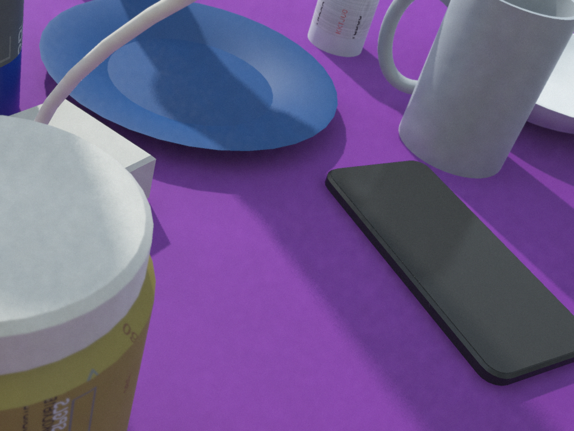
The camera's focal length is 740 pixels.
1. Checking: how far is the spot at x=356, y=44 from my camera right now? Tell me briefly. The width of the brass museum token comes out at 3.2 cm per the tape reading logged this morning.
56.9 cm.
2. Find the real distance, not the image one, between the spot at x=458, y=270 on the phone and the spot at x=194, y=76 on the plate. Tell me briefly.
21.3 cm or so.
